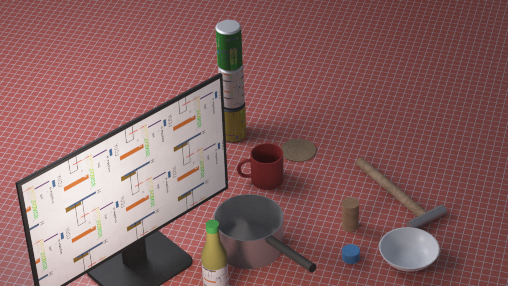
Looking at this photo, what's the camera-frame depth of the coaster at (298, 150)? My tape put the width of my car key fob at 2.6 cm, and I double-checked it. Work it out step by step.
Real size ≈ 8.8 cm
Opposite edges: (282, 150), (315, 150)
Size in pixels = 315 − 282 = 33 px
Focal length ≈ 1310 px
Distance = focal length × real size / size in pixels = 1310 × 8.8 / 33 = 349.3 cm
